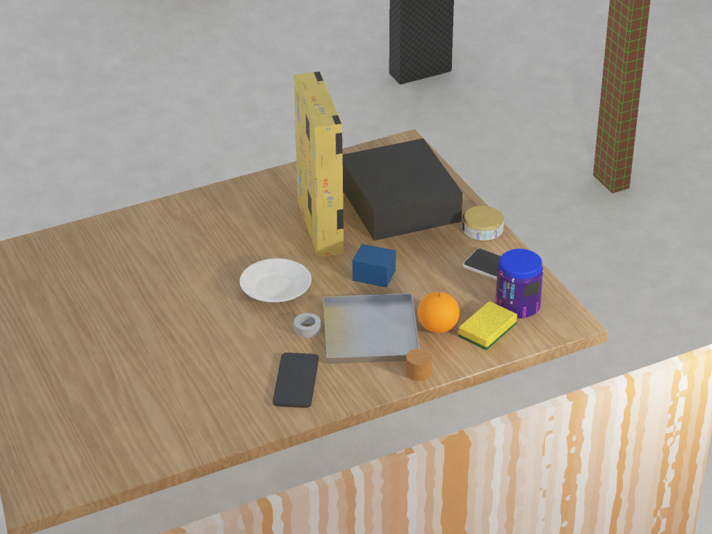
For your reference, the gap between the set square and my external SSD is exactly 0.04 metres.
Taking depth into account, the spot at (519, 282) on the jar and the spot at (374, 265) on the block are 0.3 metres apart.
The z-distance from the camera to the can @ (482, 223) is 3.47 metres.
